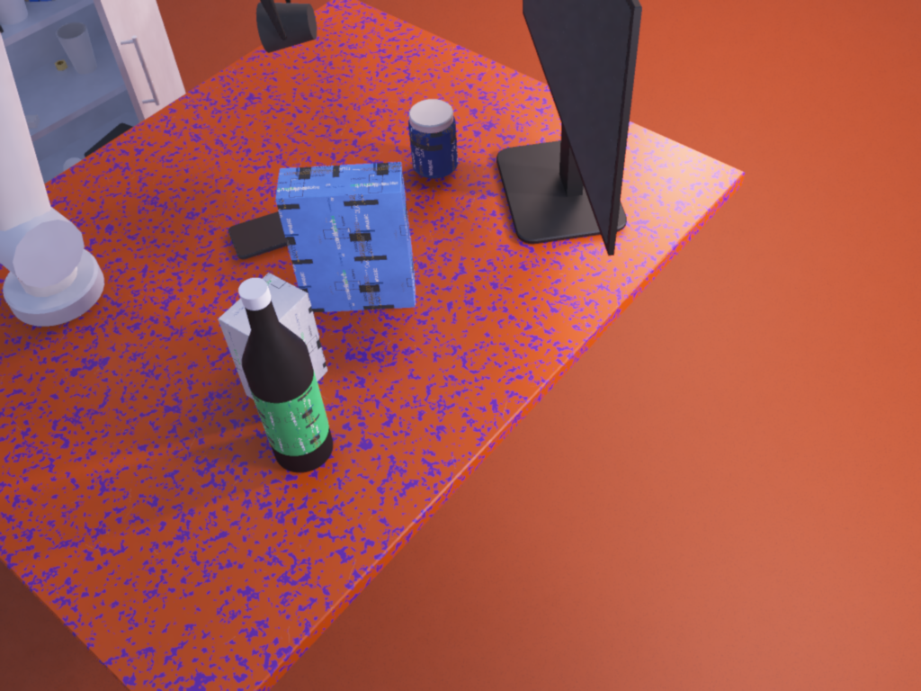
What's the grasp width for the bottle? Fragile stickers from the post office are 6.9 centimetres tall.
Around 7.3 centimetres.
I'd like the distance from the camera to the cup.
Around 145.8 centimetres.
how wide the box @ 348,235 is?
Around 16.1 centimetres.
